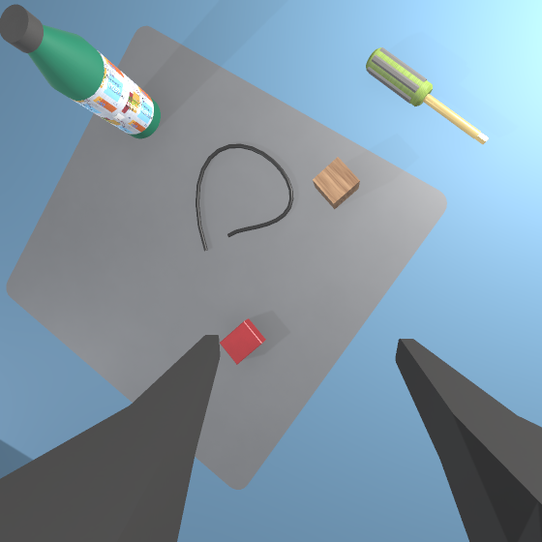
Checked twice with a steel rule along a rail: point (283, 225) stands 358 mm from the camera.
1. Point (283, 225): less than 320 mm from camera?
no
